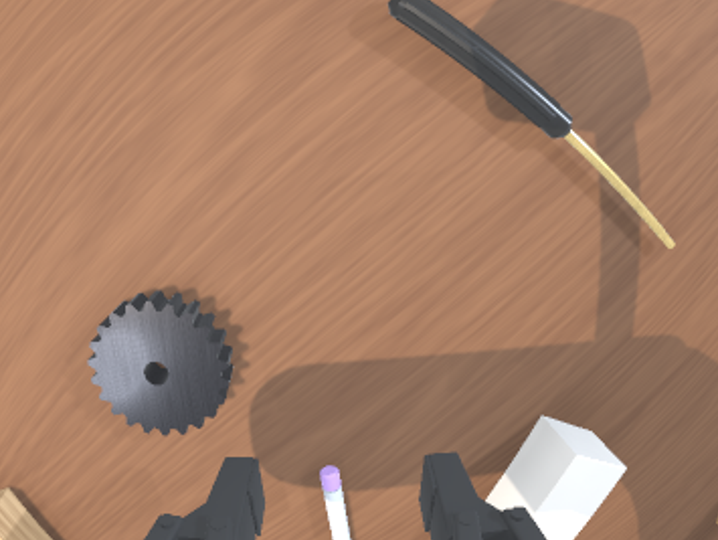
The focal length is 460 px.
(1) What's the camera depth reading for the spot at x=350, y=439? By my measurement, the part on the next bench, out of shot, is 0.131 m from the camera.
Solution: About 0.181 m.
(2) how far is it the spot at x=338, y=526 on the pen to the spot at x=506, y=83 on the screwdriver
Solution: About 0.192 m.
